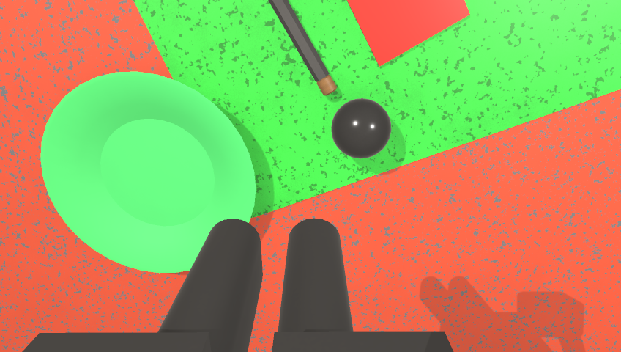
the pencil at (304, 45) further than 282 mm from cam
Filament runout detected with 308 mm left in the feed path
no
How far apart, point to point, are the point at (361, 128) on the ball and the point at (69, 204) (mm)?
It comes to 224 mm.
